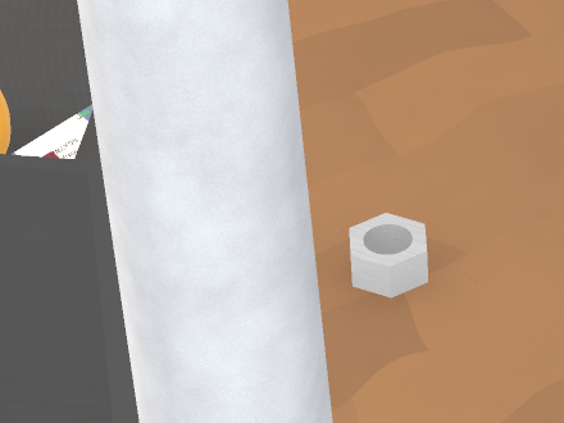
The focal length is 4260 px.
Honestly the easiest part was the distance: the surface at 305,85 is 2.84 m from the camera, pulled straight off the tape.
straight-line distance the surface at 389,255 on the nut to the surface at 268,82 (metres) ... 0.79
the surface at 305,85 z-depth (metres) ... 2.84
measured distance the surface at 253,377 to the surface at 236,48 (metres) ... 0.19
